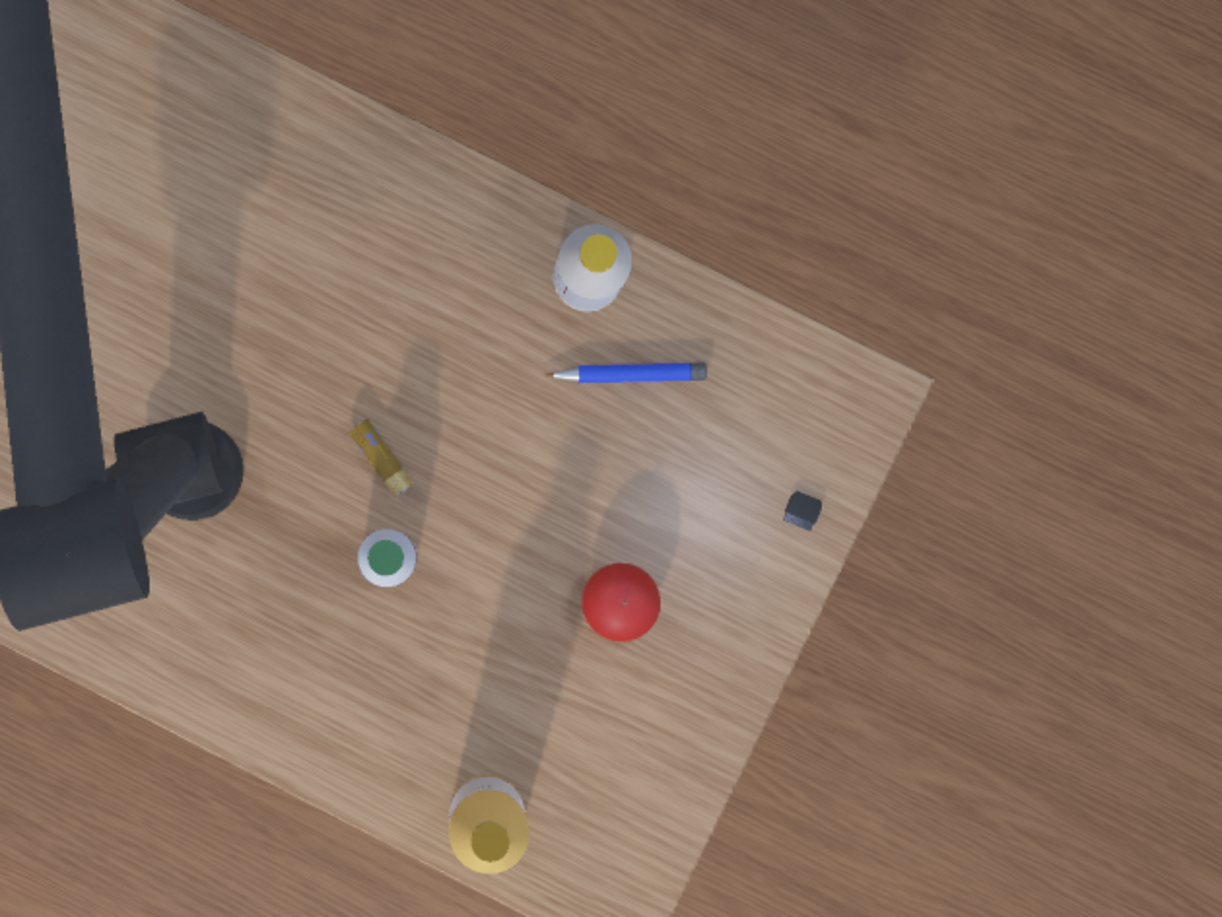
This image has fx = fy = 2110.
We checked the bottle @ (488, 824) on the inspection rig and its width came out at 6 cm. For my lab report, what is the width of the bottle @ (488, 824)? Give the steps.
Actual size = 6.0 cm (your figure)
There's nothing to calculate: the width is 6.0 cm.
